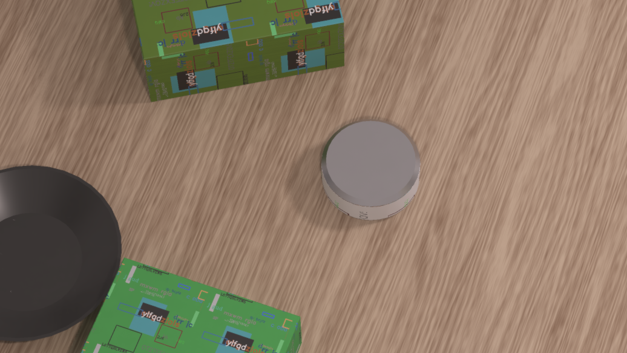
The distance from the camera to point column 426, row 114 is 183 cm.
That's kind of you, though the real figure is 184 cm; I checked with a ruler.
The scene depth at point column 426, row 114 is 184 cm.
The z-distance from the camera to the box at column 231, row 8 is 180 cm.
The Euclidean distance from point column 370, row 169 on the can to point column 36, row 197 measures 29 cm.
